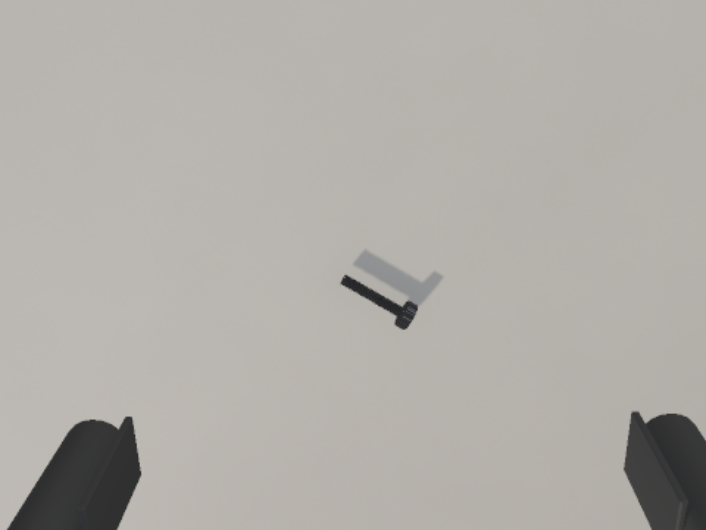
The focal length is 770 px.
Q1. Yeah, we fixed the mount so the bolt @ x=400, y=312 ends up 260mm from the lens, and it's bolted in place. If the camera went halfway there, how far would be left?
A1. 130mm

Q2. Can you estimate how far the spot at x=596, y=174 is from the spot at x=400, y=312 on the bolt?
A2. Roughly 78mm

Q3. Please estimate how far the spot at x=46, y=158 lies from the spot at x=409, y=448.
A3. Roughly 162mm

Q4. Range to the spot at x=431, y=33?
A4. Roughly 234mm

